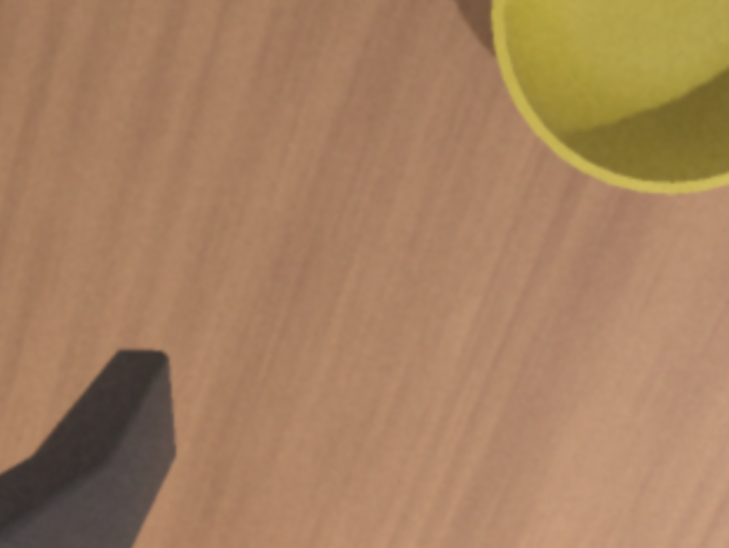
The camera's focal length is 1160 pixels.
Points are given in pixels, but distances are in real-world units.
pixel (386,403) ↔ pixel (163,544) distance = 94 mm
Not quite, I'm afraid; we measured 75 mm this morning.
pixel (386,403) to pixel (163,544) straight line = 75 mm
